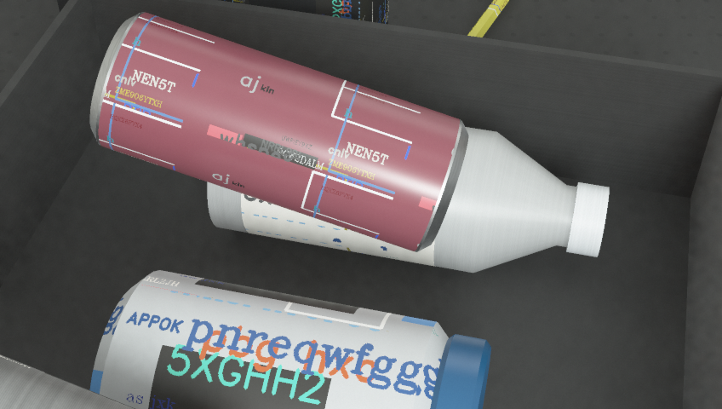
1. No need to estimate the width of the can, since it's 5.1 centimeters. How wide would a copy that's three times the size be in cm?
15.3 cm
